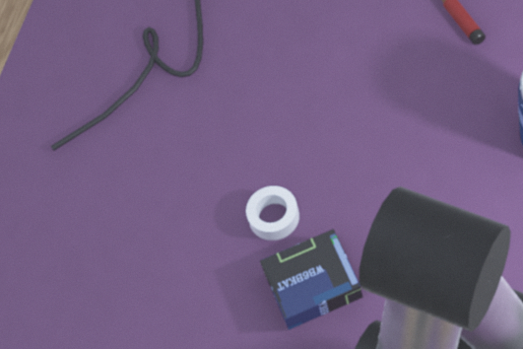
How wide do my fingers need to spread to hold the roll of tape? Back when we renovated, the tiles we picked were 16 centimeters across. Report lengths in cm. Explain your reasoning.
Depth ≈ 170.0 cm
Edges: (249, 221), (296, 205)
Apparent size = √((296 − 249)² + (221 − 205)²) = 50 px
Focal length ≈ 1680 px
Actual size = depth × apparent size ÷ focal length = 170.0 × 50 ÷ 1680 = 5.1 cm
